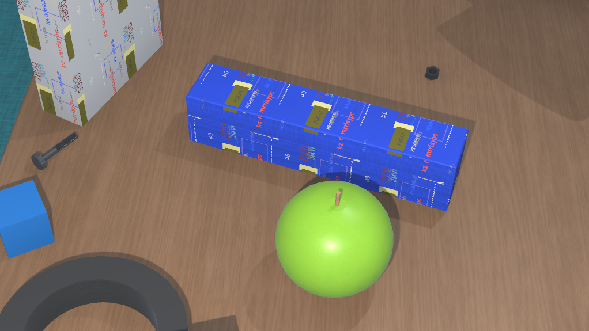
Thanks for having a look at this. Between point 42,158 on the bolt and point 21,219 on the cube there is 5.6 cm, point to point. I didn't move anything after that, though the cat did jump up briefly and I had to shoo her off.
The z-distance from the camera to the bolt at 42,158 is 49.5 cm.
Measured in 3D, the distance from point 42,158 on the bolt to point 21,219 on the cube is 5.6 cm.
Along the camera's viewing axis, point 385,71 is 56 cm out.
